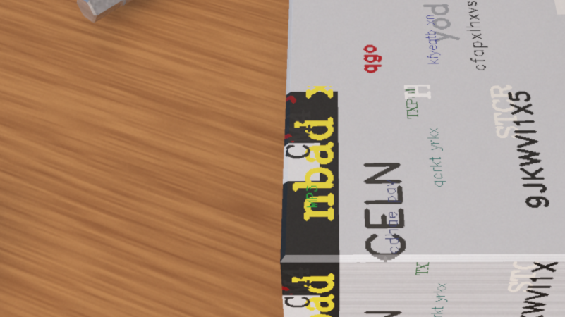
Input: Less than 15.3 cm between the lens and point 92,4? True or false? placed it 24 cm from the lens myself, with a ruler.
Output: False
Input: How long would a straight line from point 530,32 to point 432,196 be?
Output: 3.8 cm
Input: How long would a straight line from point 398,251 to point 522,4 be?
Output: 5.4 cm
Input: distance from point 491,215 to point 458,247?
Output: 0.7 cm
